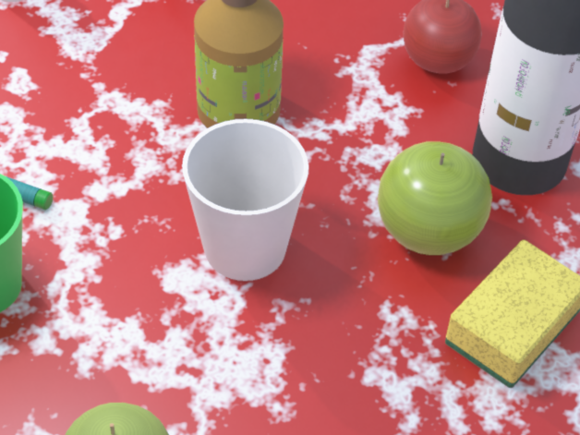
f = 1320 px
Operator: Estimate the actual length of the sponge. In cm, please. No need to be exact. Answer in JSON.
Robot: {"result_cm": 10}
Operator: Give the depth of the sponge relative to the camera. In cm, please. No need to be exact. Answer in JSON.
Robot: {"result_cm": 91}
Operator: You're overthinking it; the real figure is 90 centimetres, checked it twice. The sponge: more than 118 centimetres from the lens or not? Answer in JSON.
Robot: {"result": false}
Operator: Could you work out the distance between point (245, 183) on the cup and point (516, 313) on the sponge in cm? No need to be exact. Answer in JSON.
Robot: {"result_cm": 22}
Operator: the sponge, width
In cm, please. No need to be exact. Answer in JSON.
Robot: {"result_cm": 6}
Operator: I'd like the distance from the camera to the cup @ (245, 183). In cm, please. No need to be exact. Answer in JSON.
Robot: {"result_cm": 95}
